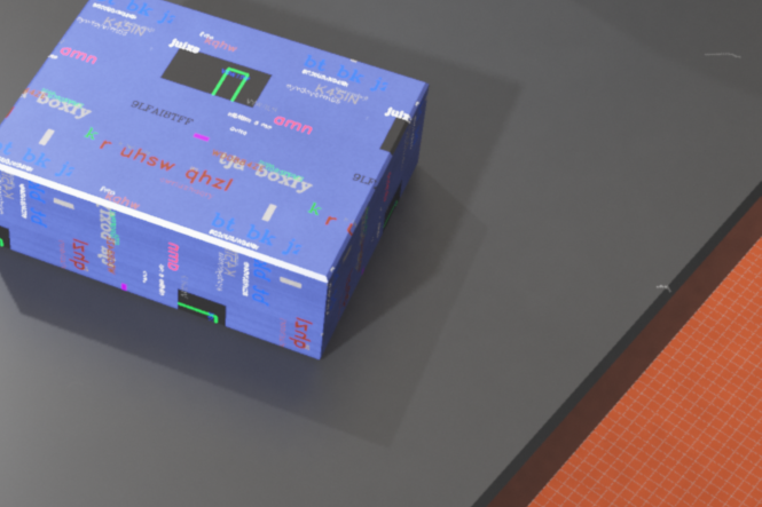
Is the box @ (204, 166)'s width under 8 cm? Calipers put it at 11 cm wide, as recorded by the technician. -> no
